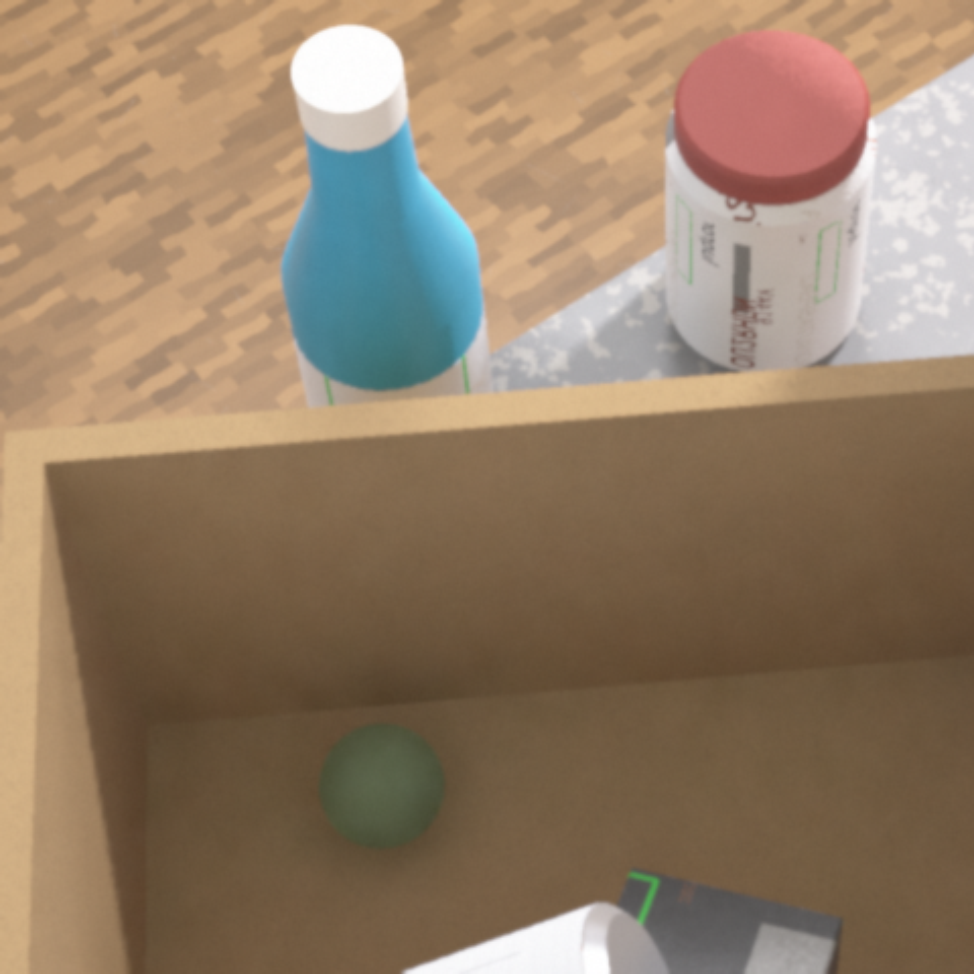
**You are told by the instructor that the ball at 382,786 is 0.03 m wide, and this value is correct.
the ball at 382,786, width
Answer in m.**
0.03 m.

